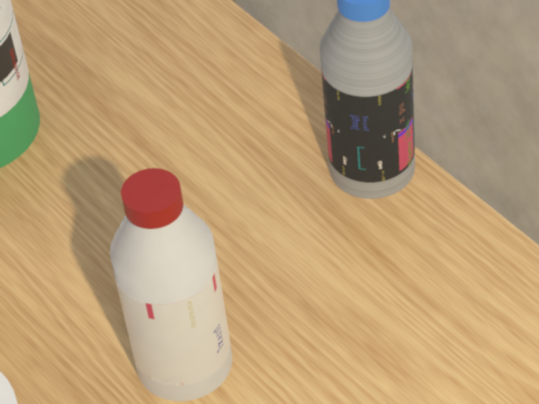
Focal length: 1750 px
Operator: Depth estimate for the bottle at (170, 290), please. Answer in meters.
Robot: roughly 0.902 meters
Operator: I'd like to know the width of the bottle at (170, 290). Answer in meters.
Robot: roughly 0.052 meters
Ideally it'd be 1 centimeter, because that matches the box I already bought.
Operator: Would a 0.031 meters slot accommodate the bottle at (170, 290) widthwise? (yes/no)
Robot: no
